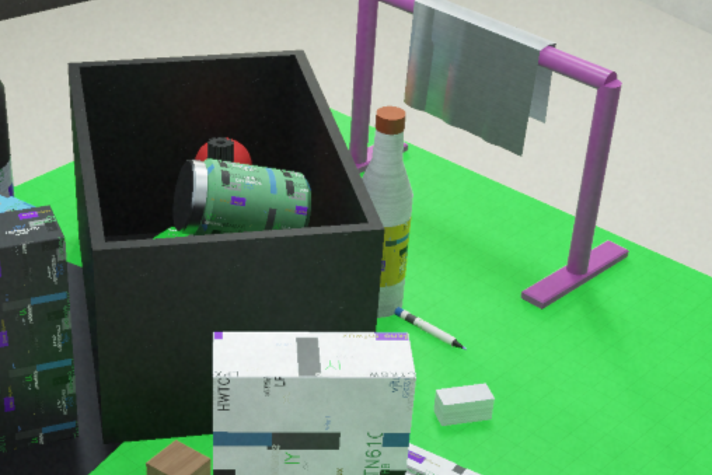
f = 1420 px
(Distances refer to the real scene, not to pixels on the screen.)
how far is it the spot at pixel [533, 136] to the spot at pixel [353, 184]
8.5 feet
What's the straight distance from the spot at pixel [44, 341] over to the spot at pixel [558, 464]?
1.6 feet
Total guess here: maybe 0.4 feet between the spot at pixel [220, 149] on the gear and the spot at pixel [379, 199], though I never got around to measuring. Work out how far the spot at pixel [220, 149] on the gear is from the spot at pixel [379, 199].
0.6 feet
